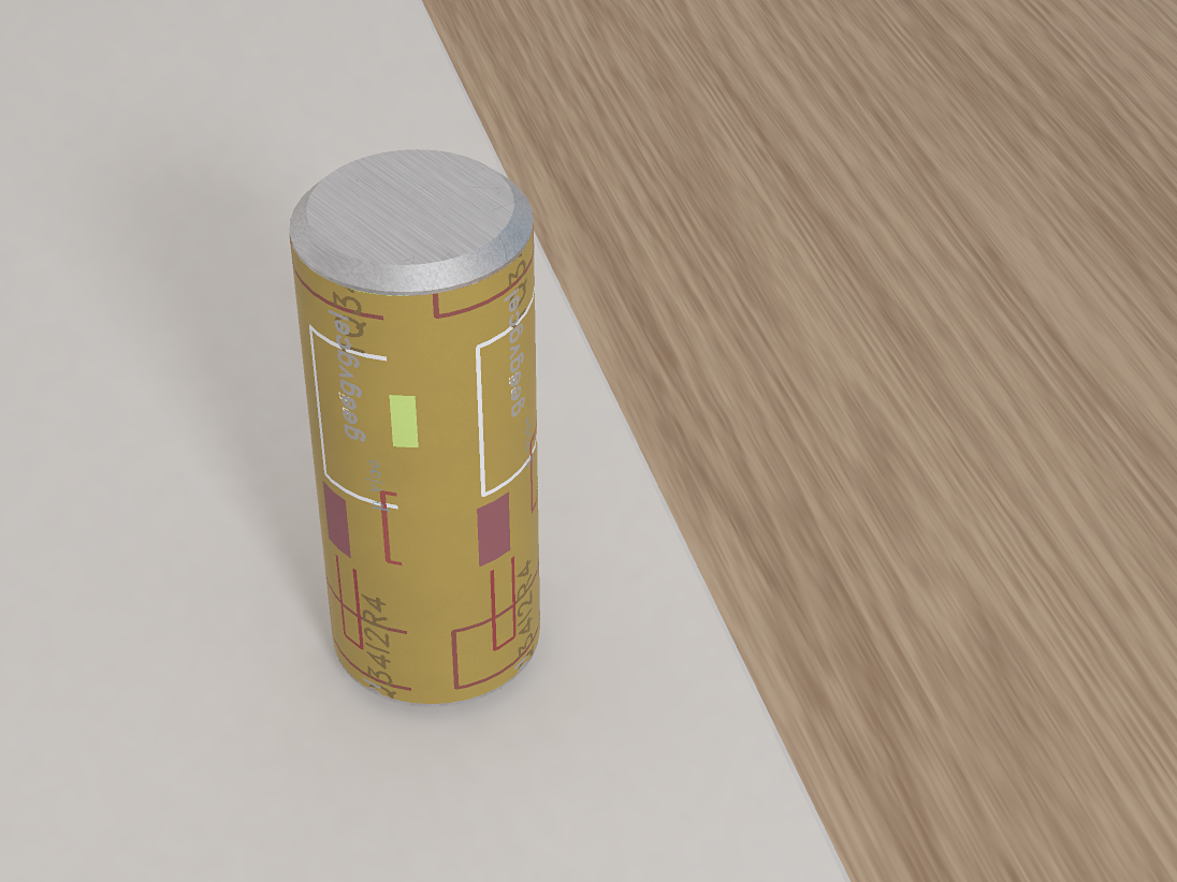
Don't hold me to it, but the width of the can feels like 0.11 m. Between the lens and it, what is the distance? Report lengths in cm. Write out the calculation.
Actual size ≈ 5.1 cm
Opposite edges: (310, 431), (535, 425)
Size in the image = √((535 − 310)² + (431 − 425)²) = 225 px
Focal length ≈ 2100 px
Depth = focal length × actual size ÷ size in the image = 2100 × 5.1 ÷ 225 = 47.6 cm
